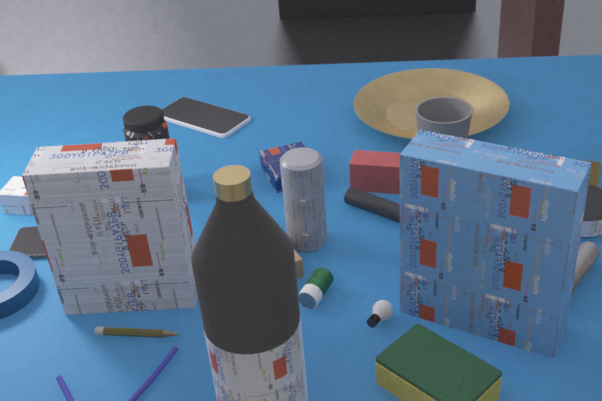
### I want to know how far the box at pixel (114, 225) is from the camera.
It's roughly 91.7 centimetres from the lens.

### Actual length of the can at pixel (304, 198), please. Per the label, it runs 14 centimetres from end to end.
14 centimetres end to end.

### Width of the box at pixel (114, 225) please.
17.5 centimetres wide.

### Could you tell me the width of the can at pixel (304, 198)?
5.2 centimetres wide.

